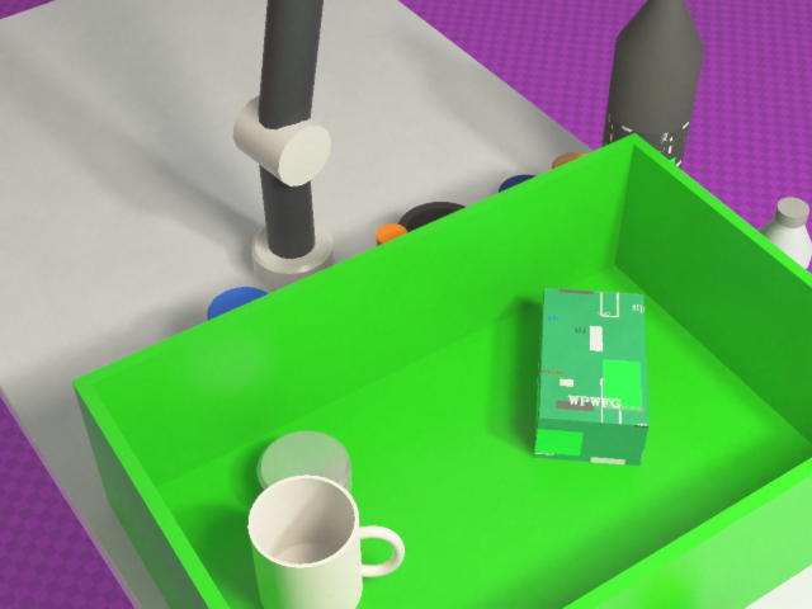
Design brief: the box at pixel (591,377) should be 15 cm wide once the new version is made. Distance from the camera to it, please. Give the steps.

Actual size ≈ 10.0 cm
Opposite edges: (539, 374), (646, 378)
Apparent size = sqrt((646 - 539)^2 + (378 - 374)^2) = 107 px
Focal length ≈ 1250 px
Distance from the camera = focal length * actual size / apparent size = 1250 * 10.0 / 107 = 116.8 cm
